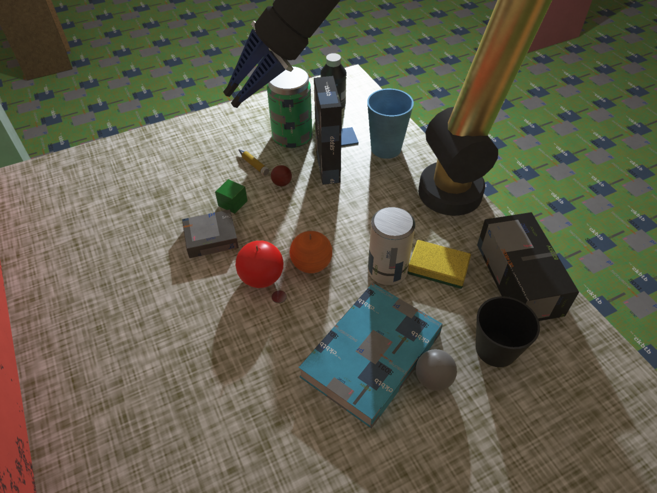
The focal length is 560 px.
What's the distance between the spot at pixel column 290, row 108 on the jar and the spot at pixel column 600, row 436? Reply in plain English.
About 0.74 m apart.
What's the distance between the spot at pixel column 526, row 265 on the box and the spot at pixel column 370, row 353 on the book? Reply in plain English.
Roughly 0.278 m.
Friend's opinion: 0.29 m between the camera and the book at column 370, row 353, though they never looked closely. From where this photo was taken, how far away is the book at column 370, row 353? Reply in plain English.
The camera is 0.795 m from the book at column 370, row 353.
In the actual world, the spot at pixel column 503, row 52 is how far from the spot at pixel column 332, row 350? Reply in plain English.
~0.492 m
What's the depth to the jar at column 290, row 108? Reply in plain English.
Depth: 1.052 m.
